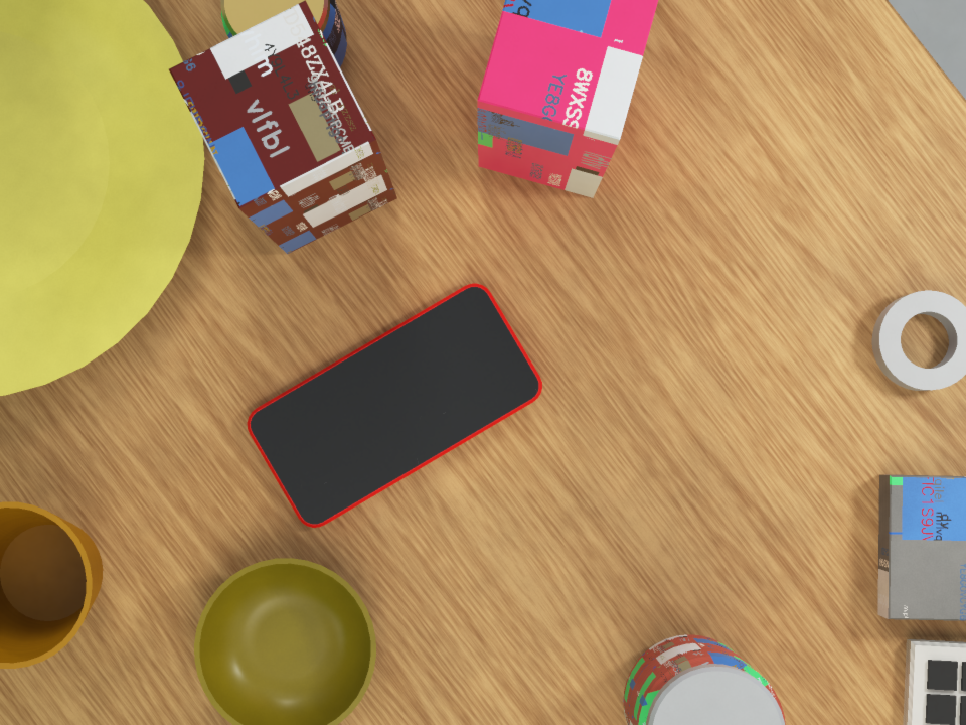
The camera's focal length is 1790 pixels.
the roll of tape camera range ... 1003 millimetres
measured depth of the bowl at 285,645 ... 1012 millimetres
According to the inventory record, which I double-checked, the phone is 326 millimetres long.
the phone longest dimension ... 326 millimetres
